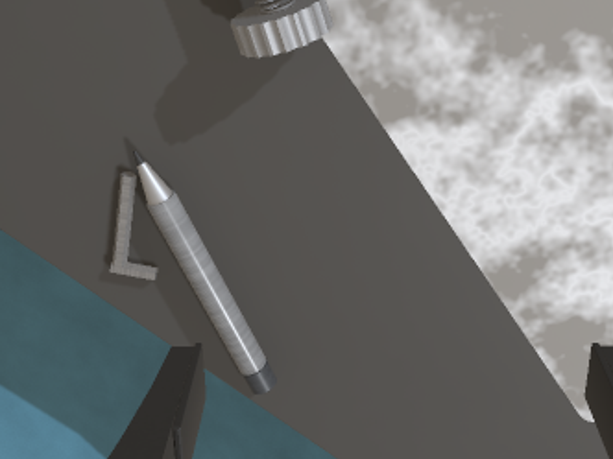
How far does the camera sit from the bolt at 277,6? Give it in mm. around 319 millimetres
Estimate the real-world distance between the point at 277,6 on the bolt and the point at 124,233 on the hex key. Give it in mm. around 137 millimetres
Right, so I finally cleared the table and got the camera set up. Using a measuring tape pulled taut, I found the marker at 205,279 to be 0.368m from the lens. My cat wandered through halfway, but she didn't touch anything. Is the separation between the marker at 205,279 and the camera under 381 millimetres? yep
